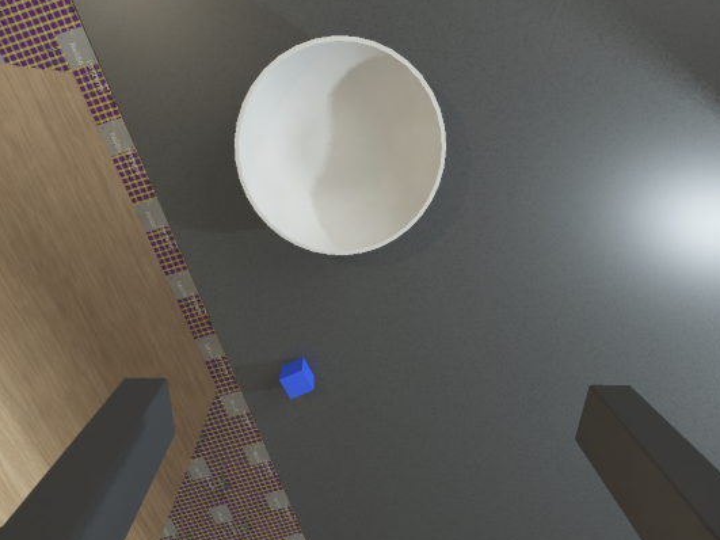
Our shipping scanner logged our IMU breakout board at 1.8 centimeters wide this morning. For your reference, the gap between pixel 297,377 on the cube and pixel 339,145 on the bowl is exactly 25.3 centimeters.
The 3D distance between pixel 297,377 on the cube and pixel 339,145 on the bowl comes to 25.3 centimeters.
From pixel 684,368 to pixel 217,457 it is 153.4 centimeters.
